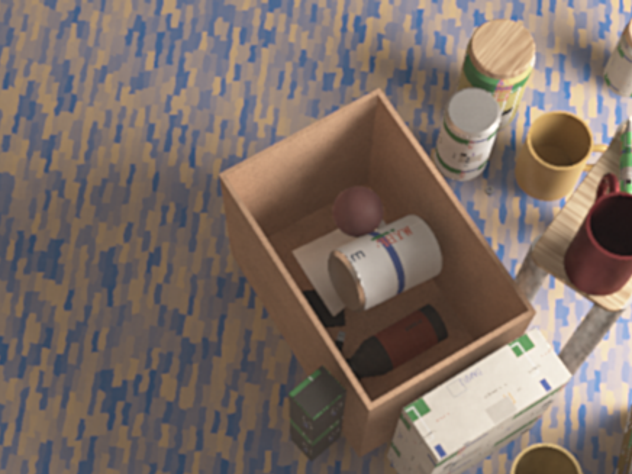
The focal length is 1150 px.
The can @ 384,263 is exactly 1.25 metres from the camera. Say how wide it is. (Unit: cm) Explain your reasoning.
Depth = 125.0 cm (given)
Edge pixels: (371, 233), (399, 292)
Span in pixels = √((399 - 371)² + (292 - 233)²) = 65 px
True span = depth · span in pixels / focal length = 125.0 · 65 / 1150 = 7.1 cm
